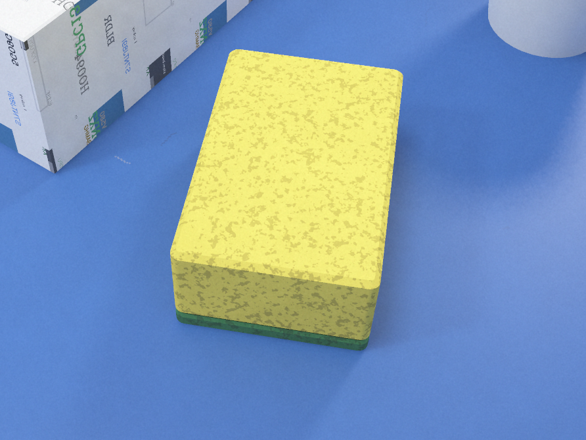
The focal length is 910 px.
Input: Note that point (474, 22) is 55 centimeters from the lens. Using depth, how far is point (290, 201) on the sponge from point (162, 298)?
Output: 7.7 centimeters
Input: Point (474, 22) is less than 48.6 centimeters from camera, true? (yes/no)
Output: No
